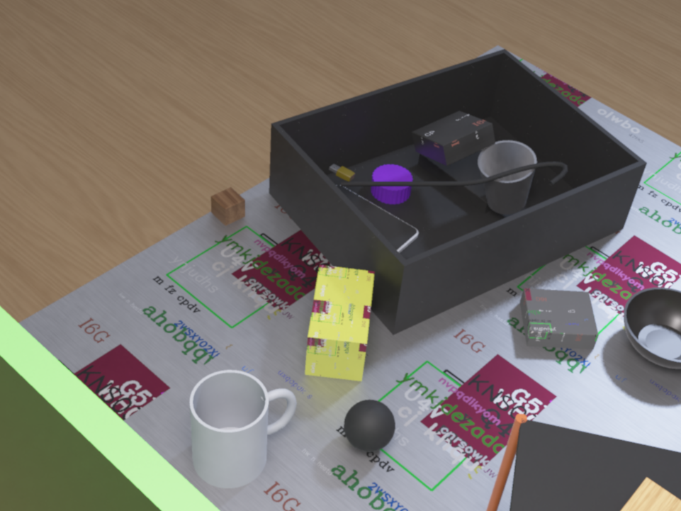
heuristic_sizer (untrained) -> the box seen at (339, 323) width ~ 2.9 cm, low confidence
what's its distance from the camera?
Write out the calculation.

Physical span ≈ 6.6 cm
Edge pixels: (310, 319), (368, 326)
Span in pixels = √((368 - 310)² + (326 - 319)²) = 58 px
Focal length ≈ 1020 px
Distance from the camera = focal length × physical span / span in pixels = 1020 × 6.6 / 58 = 116.1 cm
